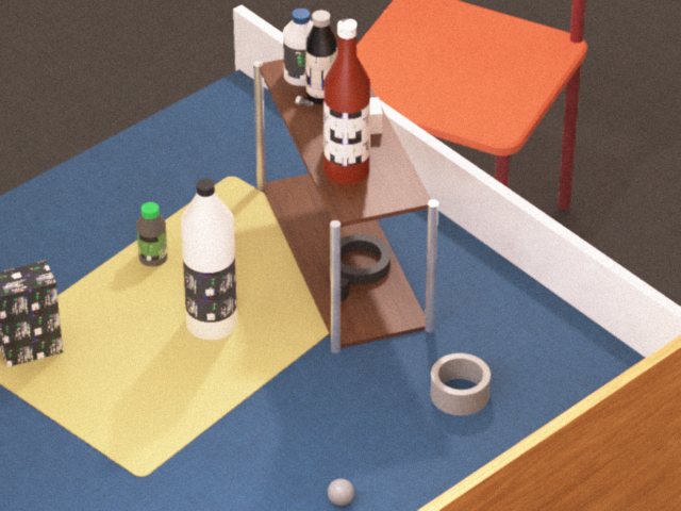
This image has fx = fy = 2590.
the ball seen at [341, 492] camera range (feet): 13.5
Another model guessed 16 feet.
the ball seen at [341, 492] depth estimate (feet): 13.5
